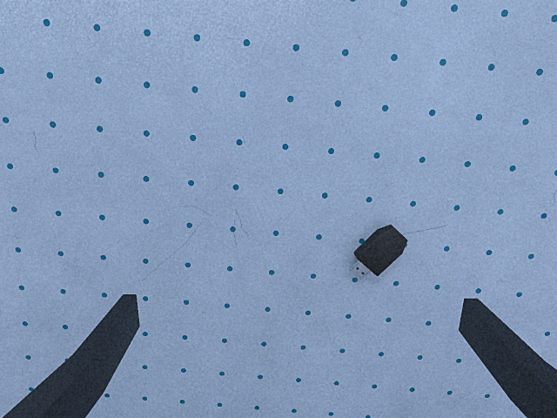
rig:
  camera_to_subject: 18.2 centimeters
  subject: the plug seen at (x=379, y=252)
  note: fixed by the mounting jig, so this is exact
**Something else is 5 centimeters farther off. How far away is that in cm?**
23.2

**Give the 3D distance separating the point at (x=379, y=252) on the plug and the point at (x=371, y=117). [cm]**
6

